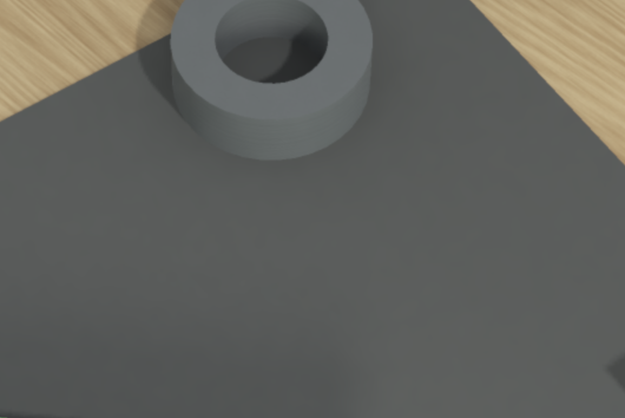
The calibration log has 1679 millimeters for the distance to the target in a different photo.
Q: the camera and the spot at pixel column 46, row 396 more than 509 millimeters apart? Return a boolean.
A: true
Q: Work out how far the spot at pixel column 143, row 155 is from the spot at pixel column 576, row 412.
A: 142 millimeters
